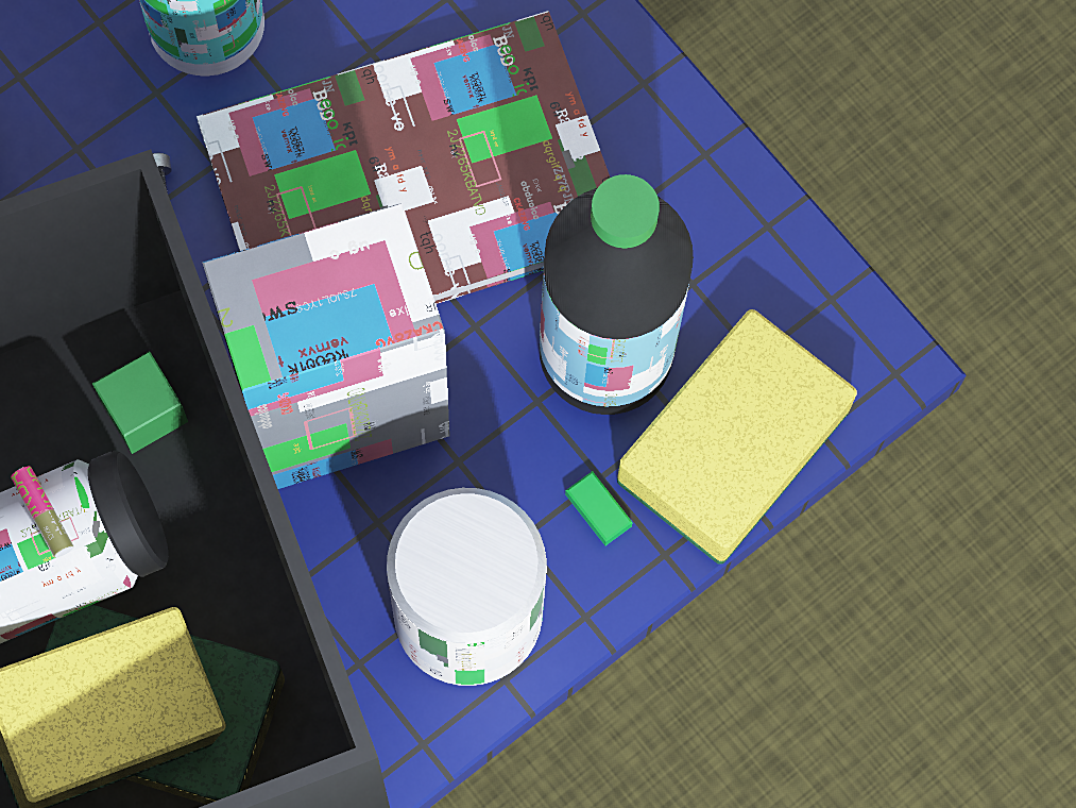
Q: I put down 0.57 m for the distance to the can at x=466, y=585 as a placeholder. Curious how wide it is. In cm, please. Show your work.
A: Distance from the camera ≈ 124.6 cm
Endpoints: (389, 586), (544, 586)
Size in pixels = 544 − 389 = 155 px
Focal length ≈ 2700 px
Actual size = distance from the camera × size in pixels ÷ focal length = 124.6 × 155 ÷ 2700 = 7.2 cm
